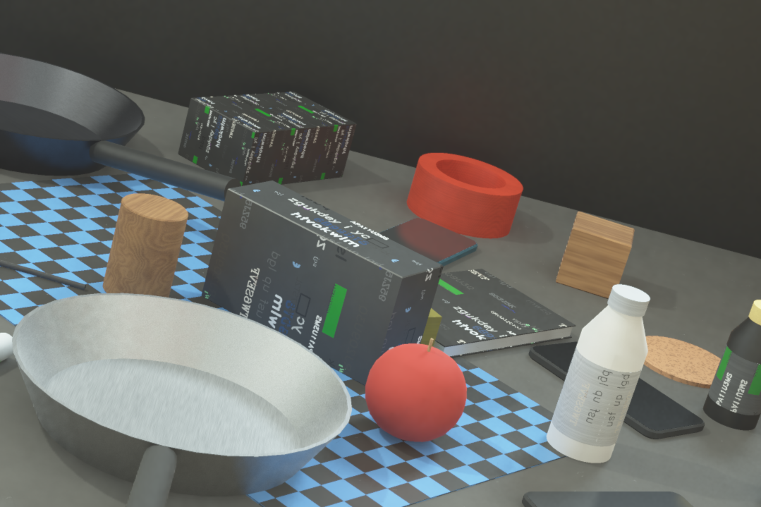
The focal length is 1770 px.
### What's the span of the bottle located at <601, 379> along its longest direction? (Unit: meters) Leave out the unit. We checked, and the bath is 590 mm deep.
0.14

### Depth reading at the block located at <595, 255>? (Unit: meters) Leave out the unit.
1.74

